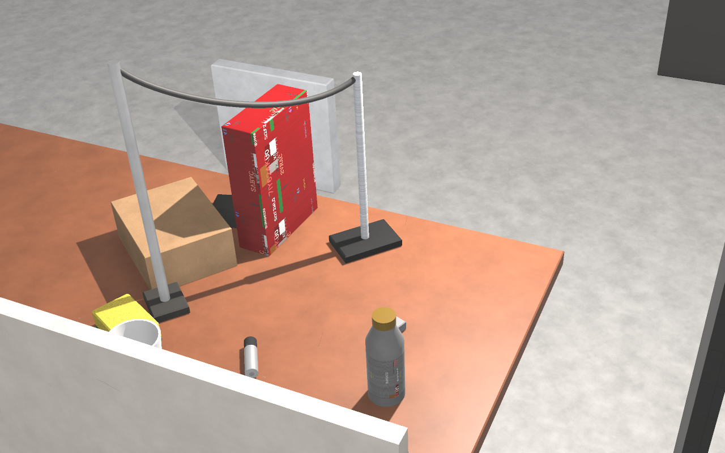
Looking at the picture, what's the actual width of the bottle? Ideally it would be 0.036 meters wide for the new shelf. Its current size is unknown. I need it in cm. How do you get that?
Depth: about 111.5 cm
Endpoints: (366, 357), (404, 356)
Size in the image = sqrt((404 - 366)^2 + (357 - 356)^2) = 38 px
Focal length: about 890 px
Physical size = depth * size in the image / focal length = 111.5 * 38 / 890 = 4.8 cm
